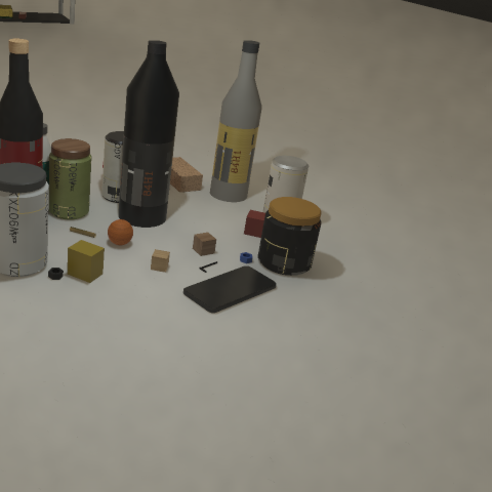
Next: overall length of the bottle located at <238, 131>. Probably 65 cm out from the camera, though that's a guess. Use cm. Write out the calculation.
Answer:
Distance ≈ 124.3 cm
Edge pixels: (226, 201), (252, 41)
Apparent size = √((252 − 226)² + (201 − 41)²) = 162 px
Focal length ≈ 660 px
Actual size = distance × apparent size ÷ focal length = 124.3 × 162 ÷ 660 = 30.5 cm
